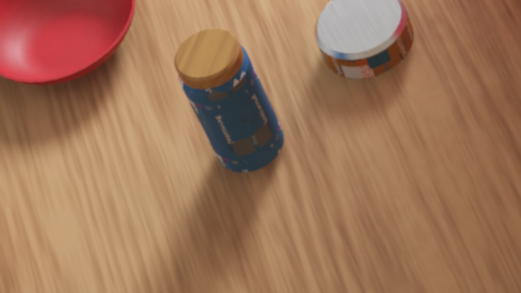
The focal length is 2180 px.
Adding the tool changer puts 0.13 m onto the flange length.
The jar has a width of 0.06 m.
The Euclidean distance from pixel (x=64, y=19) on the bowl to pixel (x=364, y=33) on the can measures 0.32 m.
